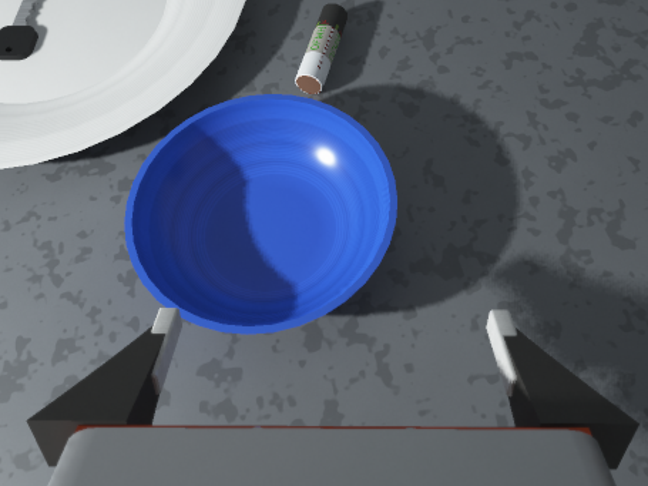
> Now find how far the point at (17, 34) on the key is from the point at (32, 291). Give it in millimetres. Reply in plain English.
My estimate is 152 mm.
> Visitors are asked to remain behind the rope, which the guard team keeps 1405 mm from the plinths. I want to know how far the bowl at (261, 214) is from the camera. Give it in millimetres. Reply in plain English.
It's about 256 mm away.
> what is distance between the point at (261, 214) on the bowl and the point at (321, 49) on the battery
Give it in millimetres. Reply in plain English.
Close to 92 mm.
